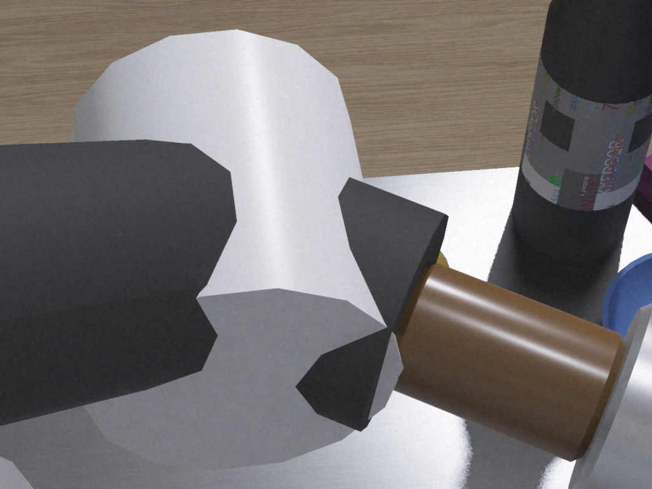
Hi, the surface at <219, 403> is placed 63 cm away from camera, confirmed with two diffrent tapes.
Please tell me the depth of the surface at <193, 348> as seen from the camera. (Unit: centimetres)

58.5 cm

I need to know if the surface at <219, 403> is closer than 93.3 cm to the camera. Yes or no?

yes

